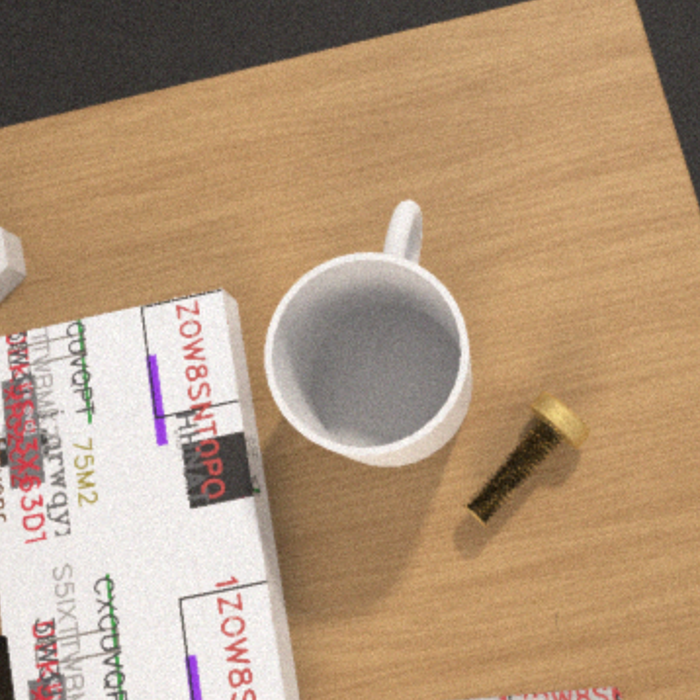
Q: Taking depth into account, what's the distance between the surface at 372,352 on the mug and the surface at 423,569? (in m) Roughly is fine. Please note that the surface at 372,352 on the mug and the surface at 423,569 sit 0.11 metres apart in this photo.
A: 0.11
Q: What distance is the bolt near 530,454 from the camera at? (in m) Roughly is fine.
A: 0.42
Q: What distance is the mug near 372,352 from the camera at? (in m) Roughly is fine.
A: 0.46
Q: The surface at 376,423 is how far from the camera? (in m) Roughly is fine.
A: 0.46
